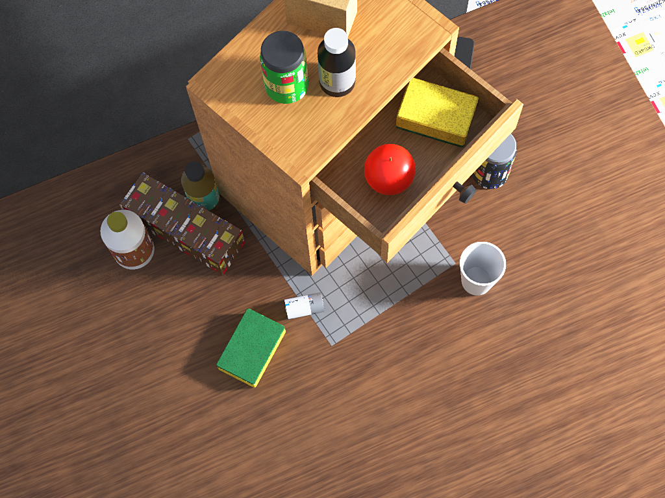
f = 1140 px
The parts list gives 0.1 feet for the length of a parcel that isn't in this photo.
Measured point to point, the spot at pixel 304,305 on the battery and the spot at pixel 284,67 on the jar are 1.7 feet apart.
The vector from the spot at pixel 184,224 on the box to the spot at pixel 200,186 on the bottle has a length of 0.2 feet.
